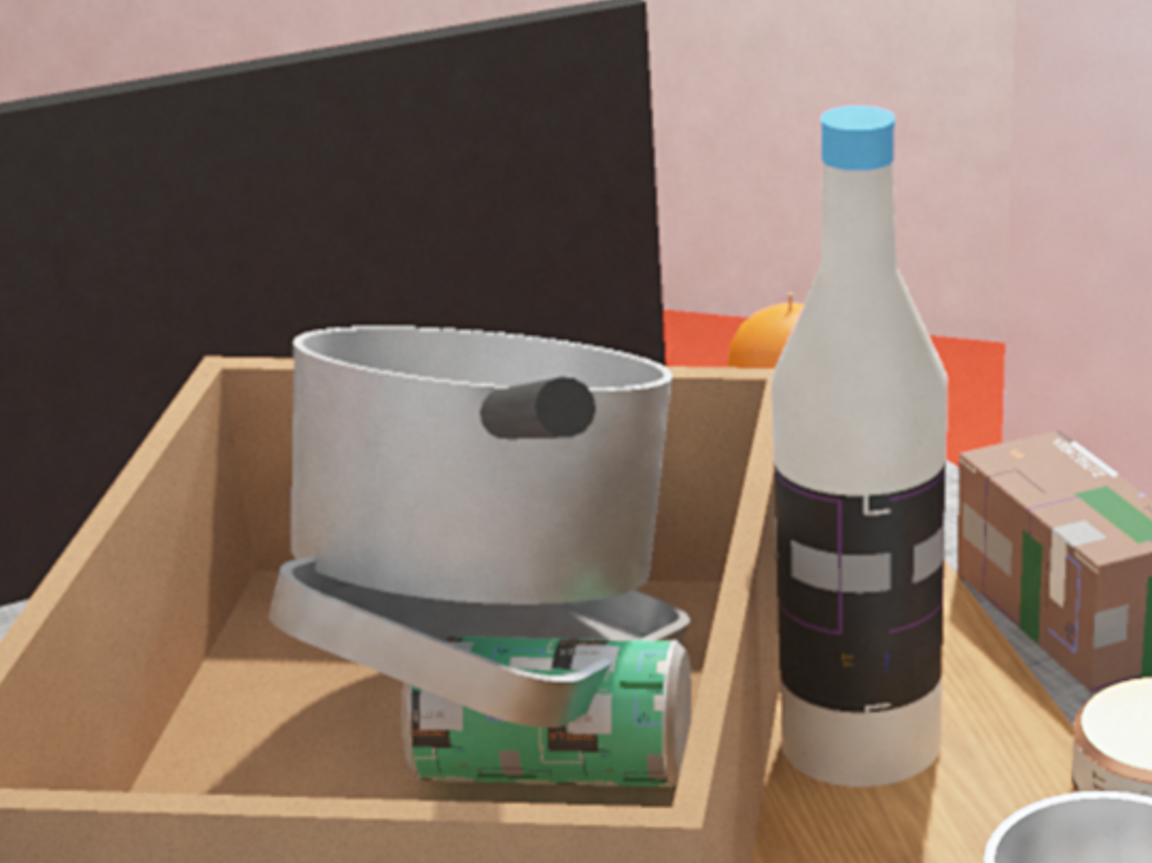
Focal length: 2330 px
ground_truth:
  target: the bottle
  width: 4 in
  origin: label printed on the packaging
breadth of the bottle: 4 in
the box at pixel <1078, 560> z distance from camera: 61 in
